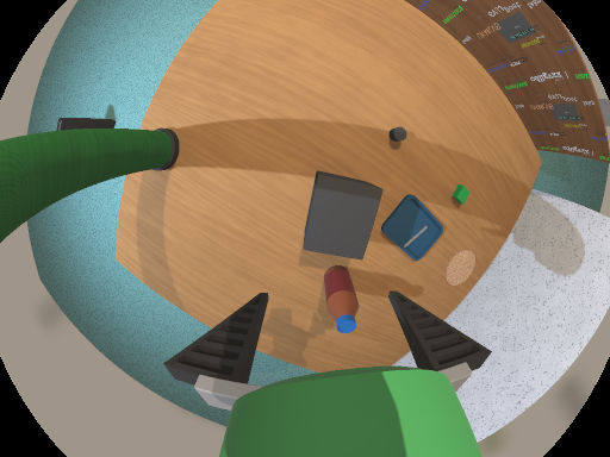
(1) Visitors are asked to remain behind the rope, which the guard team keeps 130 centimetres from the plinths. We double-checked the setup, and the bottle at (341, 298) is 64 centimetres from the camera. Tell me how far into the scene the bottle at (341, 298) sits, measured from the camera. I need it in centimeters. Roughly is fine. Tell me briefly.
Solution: 64 centimetres from the camera.
